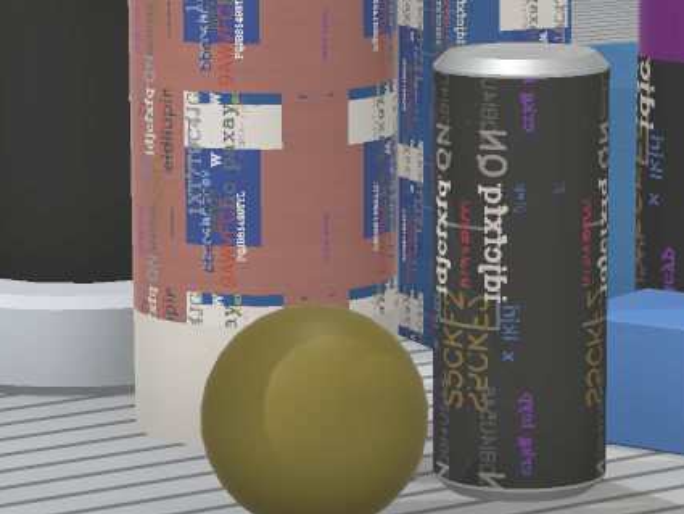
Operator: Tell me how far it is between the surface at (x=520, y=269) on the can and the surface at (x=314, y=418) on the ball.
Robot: Close to 0.092 m.
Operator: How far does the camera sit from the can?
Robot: I'd say 1.077 m.
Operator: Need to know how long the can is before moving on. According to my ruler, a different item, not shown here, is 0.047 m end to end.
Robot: That's around 0.139 m.
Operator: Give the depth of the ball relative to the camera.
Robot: Roughly 1.024 m from the viewpoint.
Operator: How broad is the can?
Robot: Something like 0.052 m.
